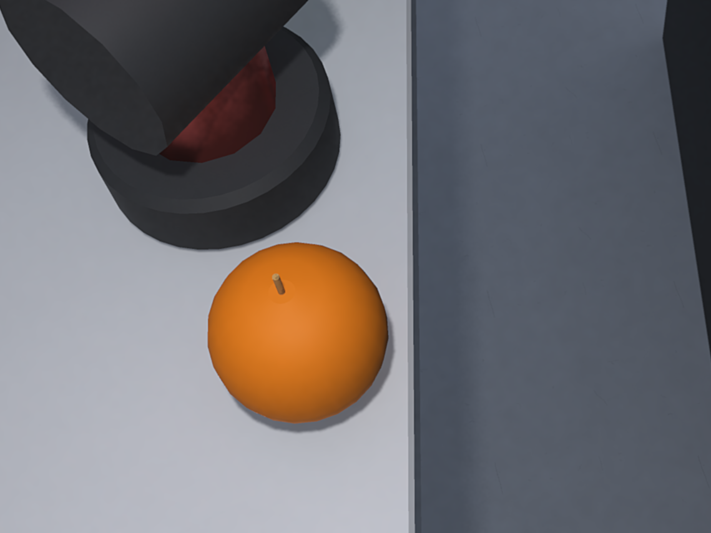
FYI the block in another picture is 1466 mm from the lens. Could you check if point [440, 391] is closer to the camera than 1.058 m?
No.

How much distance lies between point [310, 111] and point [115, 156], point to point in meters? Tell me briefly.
approx 0.08 m

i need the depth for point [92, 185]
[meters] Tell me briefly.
0.503 m or so.

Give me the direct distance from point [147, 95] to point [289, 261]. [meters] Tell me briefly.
I get 0.074 m.

